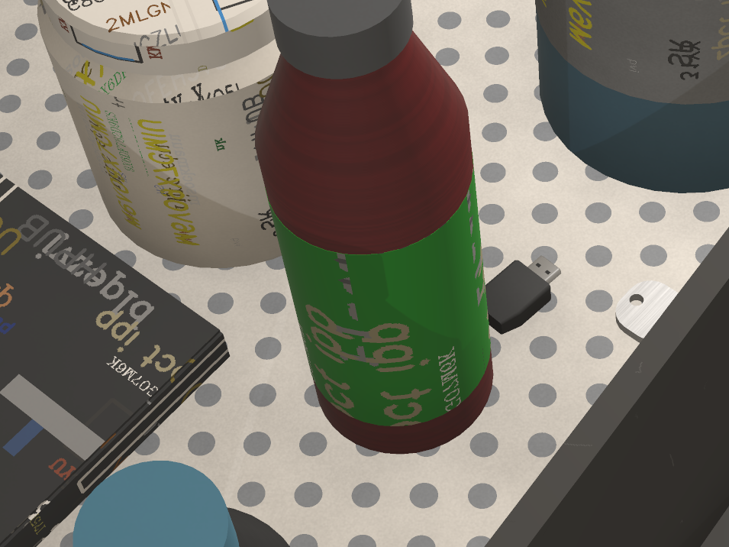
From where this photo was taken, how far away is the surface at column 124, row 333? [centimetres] about 50.7 centimetres
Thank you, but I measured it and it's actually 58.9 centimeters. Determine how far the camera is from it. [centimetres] 58.9 centimetres
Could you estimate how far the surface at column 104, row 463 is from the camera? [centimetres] about 57 centimetres
